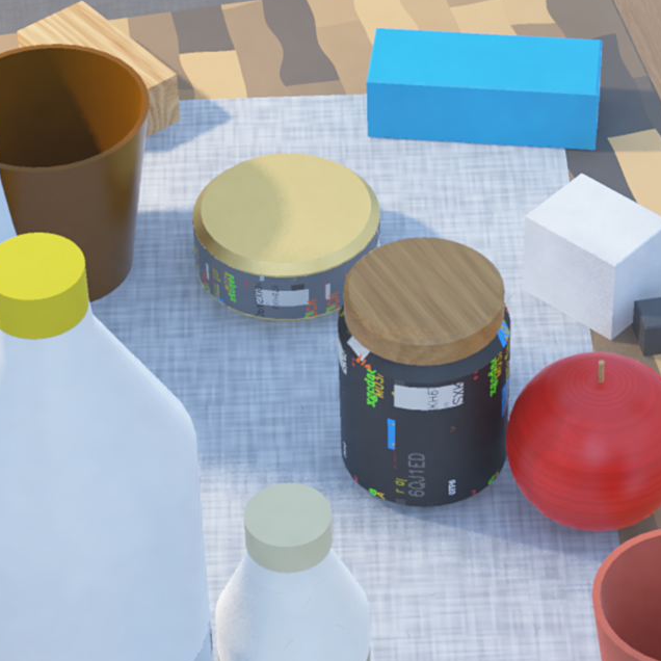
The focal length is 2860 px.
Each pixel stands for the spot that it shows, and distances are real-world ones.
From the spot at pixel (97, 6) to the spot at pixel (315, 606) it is 0.69 m.
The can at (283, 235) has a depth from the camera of 1.28 m.
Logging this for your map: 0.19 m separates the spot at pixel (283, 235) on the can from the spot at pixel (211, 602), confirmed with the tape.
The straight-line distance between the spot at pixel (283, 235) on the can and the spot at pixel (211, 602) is 0.19 m.
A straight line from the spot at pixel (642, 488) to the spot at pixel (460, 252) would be 0.12 m long.
